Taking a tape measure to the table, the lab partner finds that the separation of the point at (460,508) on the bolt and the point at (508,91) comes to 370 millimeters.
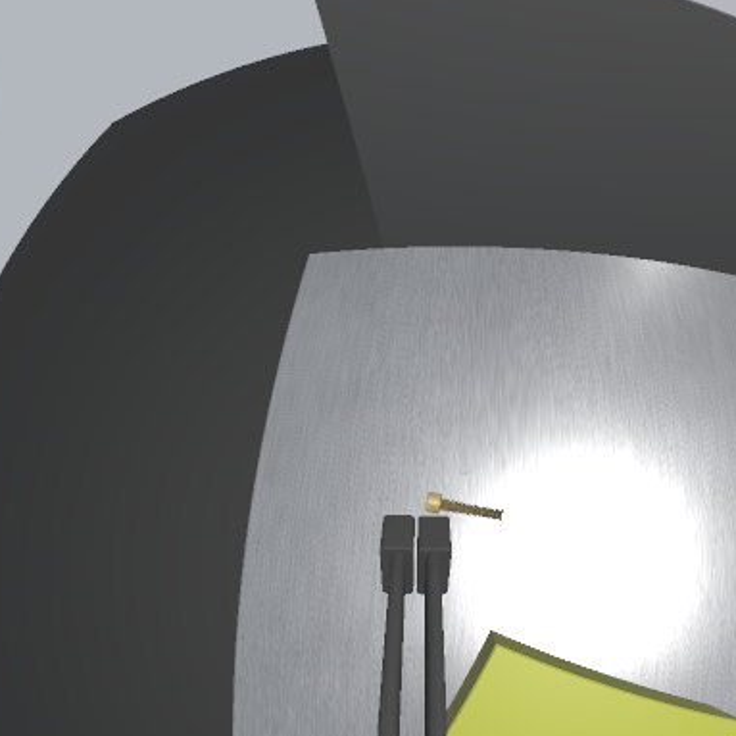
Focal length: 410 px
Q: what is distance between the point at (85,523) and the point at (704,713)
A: 1883 millimeters
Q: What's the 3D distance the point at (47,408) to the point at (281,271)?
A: 1473 millimeters
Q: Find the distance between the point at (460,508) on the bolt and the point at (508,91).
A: 370 millimeters
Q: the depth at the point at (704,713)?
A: 75 millimeters
